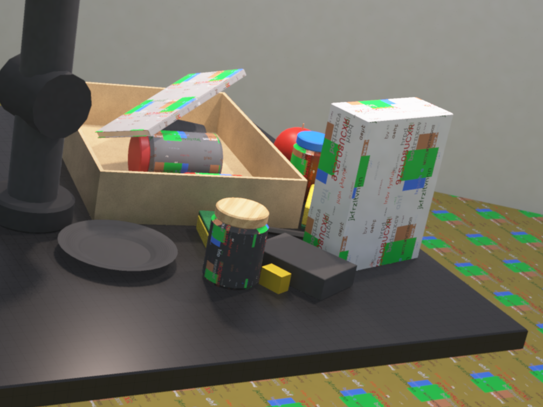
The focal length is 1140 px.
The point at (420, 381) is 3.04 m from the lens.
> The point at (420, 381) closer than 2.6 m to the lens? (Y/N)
N
